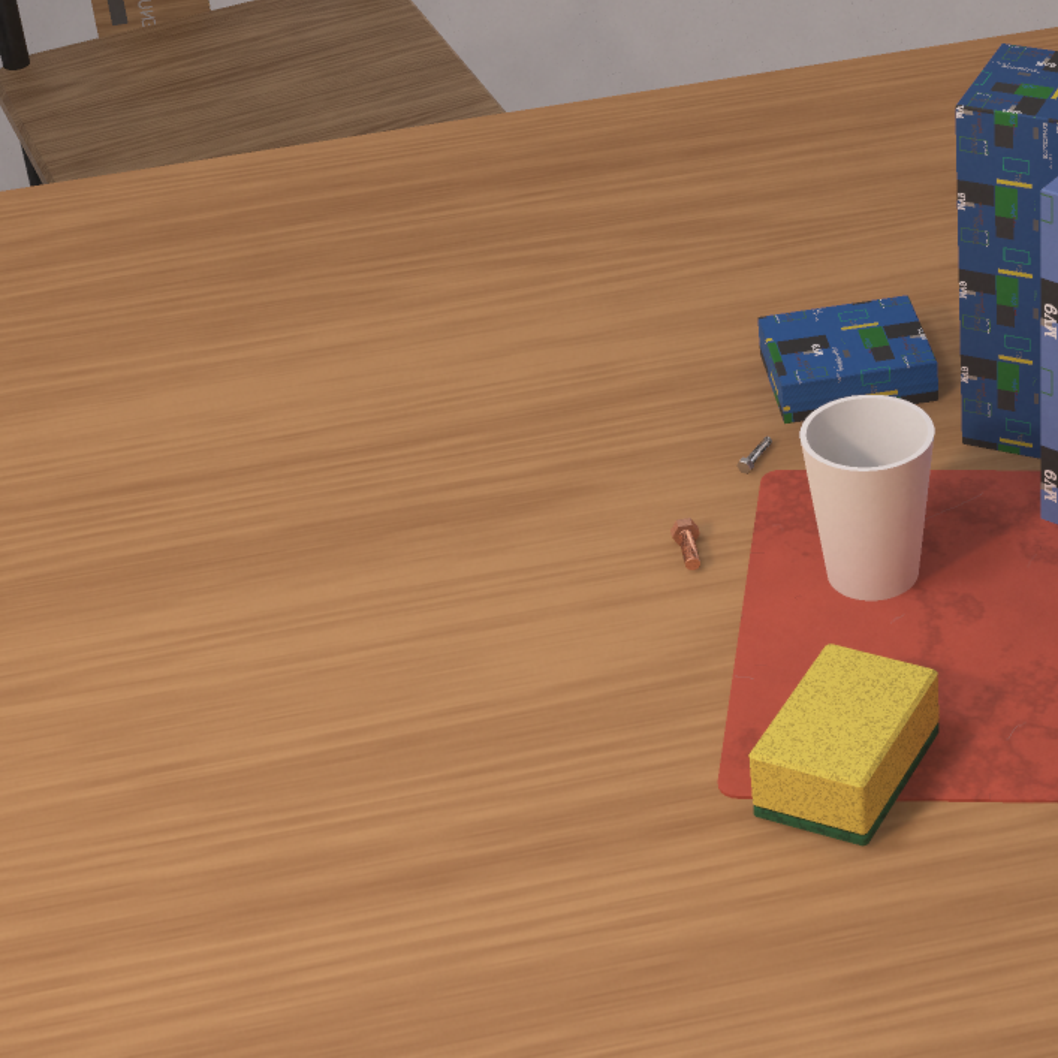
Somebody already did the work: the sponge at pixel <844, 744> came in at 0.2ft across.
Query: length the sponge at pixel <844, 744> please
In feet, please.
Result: It's 0.3ft long.
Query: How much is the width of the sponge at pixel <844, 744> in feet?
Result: From what you told me, 0.2ft.
